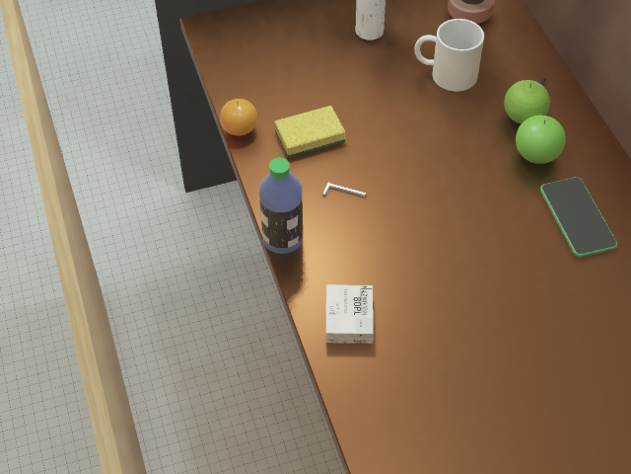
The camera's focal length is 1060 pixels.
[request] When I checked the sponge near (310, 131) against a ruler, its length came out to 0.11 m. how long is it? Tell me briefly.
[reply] The overall length of the sponge near (310, 131) works out to 0.11 m.
